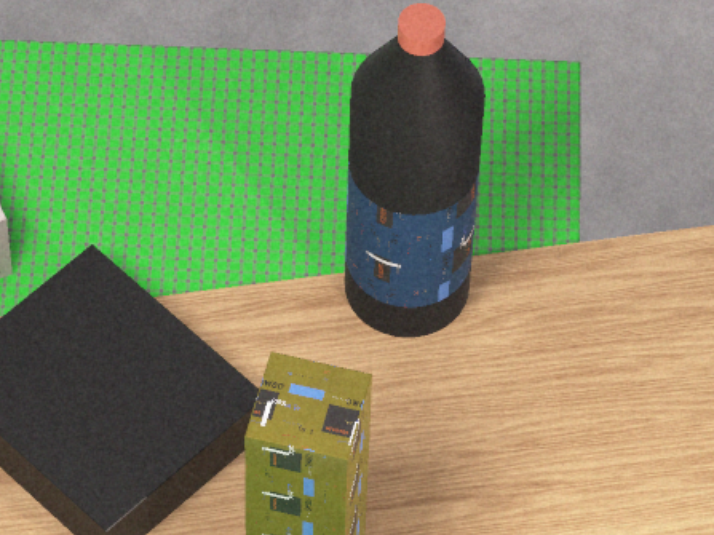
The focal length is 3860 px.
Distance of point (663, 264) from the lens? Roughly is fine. 273 centimetres
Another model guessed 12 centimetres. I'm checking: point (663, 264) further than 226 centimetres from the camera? Yes
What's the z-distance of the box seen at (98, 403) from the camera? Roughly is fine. 260 centimetres
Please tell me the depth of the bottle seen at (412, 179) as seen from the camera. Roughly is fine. 253 centimetres
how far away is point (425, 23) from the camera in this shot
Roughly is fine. 246 centimetres
